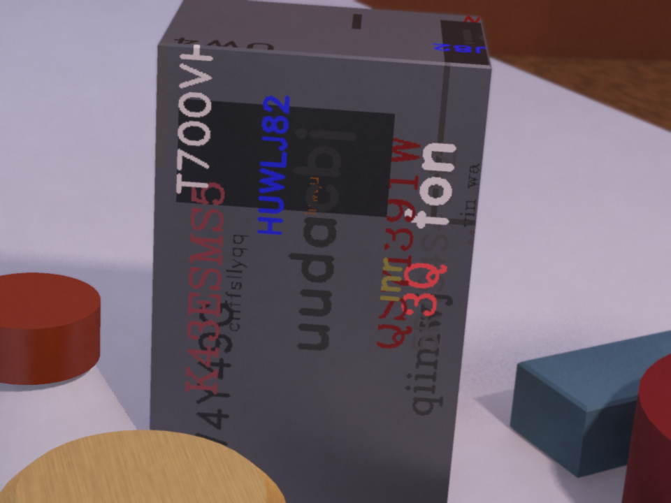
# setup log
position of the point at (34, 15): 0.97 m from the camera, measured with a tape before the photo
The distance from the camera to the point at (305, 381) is 0.42 m.
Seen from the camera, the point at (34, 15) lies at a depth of 0.97 m.
